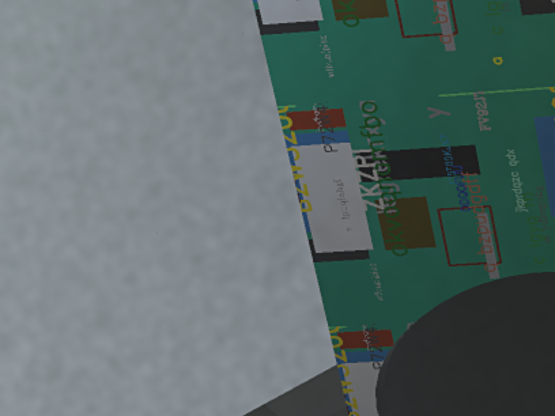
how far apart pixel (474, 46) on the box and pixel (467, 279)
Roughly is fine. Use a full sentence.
Pixel (474, 46) on the box and pixel (467, 279) are 6 centimetres apart.
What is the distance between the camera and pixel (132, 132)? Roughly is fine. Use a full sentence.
The camera is separated from pixel (132, 132) by 240 centimetres.
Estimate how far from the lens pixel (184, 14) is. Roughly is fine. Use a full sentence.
Pixel (184, 14) sits 251 centimetres from the camera.
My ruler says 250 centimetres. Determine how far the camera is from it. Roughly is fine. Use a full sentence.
In camera coordinates, pixel (184, 14) has a depth of 250 centimetres.
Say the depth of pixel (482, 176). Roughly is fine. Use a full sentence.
Relative to the camera, pixel (482, 176) sits at a depth of 71 centimetres.
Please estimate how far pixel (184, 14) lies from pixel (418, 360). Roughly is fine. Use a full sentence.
The distance from pixel (184, 14) to pixel (418, 360) is 189 centimetres.
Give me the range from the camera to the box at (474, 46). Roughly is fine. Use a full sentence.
Relative to the camera, the box at (474, 46) sits at a depth of 69 centimetres.
